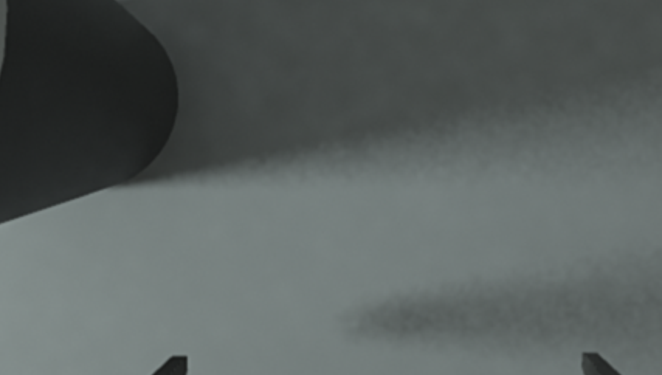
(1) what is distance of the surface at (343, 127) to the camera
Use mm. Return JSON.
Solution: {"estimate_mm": 187}
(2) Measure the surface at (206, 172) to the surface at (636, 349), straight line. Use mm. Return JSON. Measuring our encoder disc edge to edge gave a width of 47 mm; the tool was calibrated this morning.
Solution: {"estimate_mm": 137}
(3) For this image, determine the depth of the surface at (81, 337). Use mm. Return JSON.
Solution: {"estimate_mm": 198}
